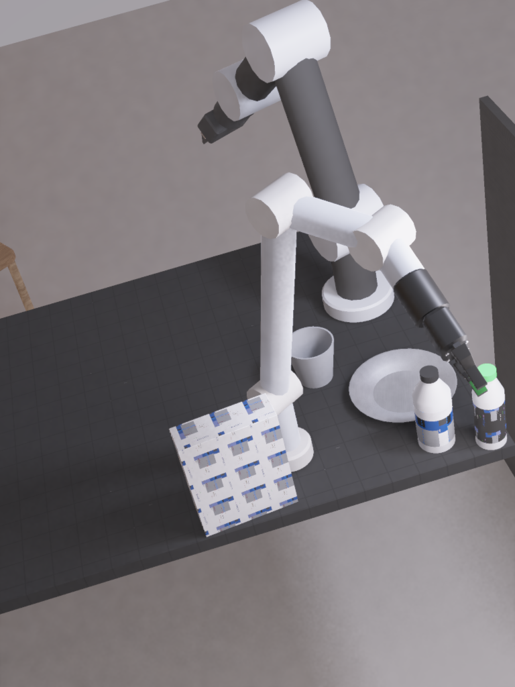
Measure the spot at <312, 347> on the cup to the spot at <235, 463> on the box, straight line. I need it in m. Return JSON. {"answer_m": 0.4}
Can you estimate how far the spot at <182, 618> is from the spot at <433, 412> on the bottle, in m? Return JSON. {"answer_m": 1.28}
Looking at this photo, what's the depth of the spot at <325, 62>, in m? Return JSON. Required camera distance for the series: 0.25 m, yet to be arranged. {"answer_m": 5.04}
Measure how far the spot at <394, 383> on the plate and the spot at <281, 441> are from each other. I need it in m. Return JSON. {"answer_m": 0.34}
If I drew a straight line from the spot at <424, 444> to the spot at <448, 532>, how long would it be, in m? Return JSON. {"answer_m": 1.09}
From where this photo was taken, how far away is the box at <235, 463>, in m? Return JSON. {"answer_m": 1.67}
